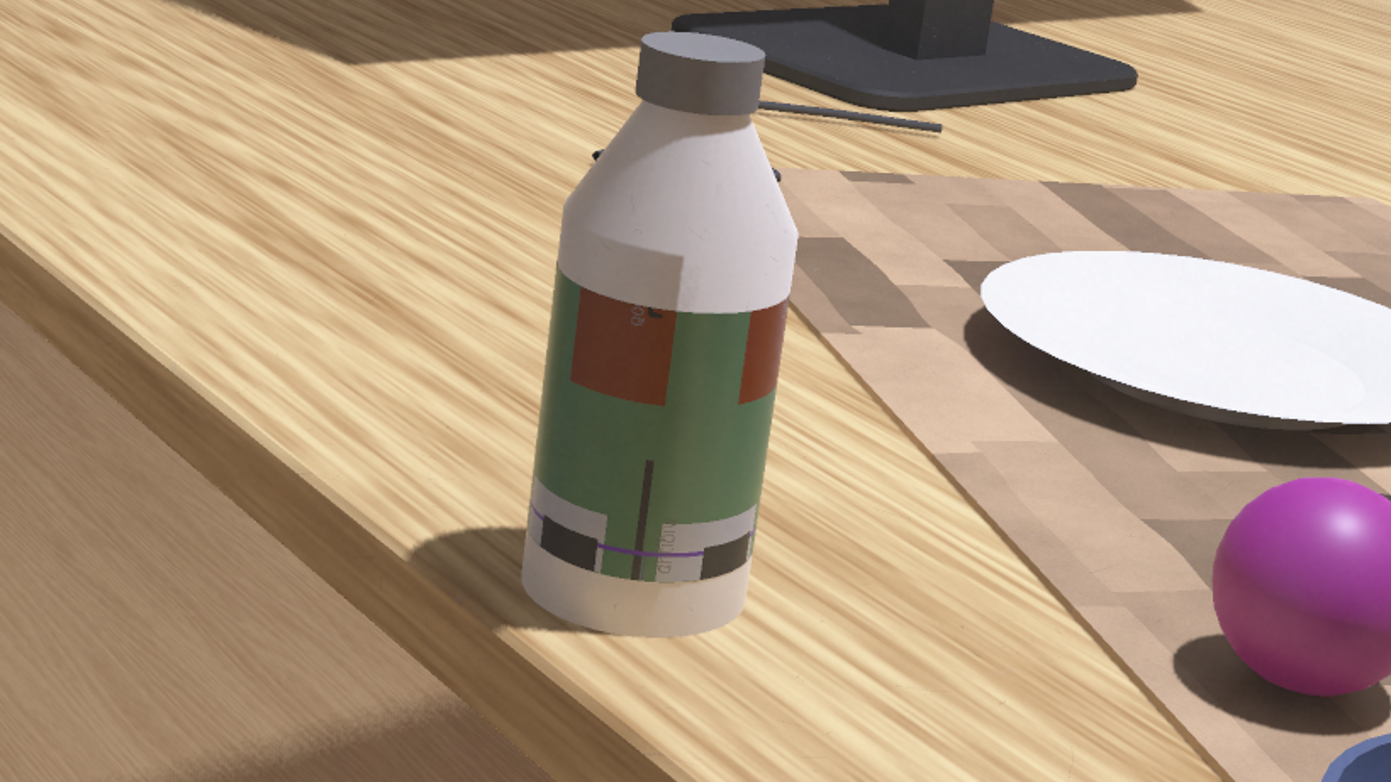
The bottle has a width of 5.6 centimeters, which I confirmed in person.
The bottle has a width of 5.6 centimeters.
